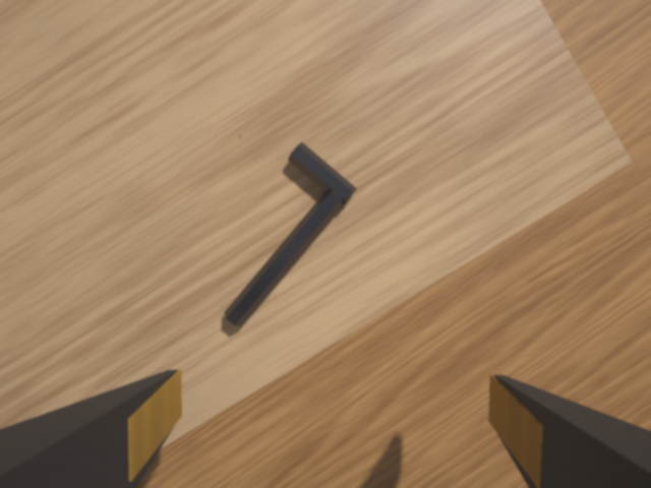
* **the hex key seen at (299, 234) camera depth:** 16.9cm
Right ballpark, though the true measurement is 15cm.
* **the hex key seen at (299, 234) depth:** 15cm
